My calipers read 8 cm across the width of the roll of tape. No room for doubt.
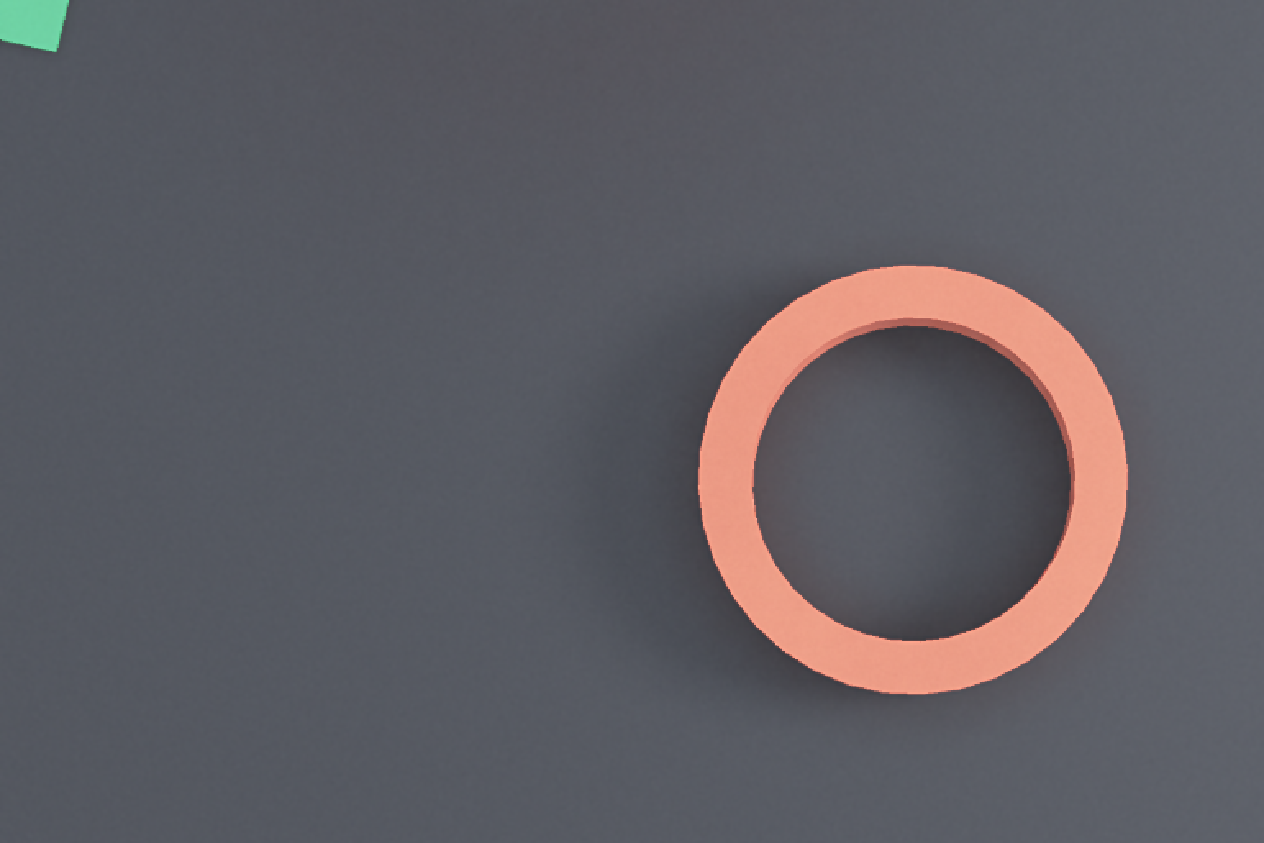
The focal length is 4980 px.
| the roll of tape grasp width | 8 cm. |
